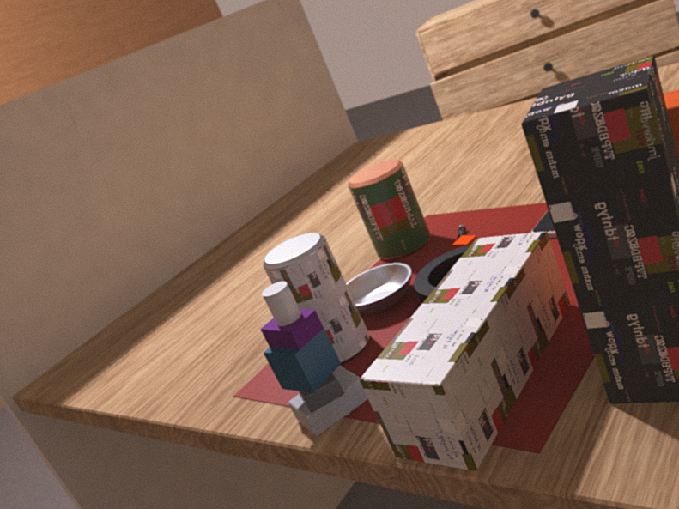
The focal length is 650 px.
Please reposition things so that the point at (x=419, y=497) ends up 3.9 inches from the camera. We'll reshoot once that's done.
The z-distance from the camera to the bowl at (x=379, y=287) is 29.8 inches.
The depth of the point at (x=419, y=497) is 53.5 inches.
